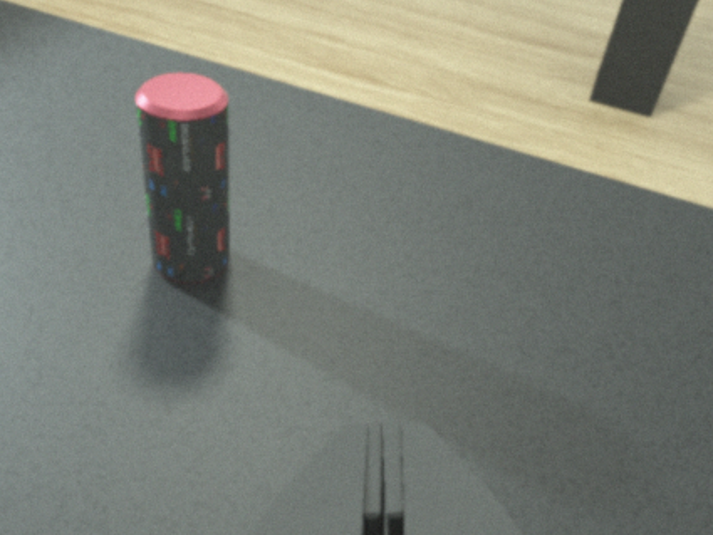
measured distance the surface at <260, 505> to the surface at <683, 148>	229.8 centimetres.
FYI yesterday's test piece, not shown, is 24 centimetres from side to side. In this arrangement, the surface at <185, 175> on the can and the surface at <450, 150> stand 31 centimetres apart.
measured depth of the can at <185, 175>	44.7 centimetres.
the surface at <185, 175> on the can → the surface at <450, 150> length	31 centimetres.
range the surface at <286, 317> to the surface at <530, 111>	209.7 centimetres.
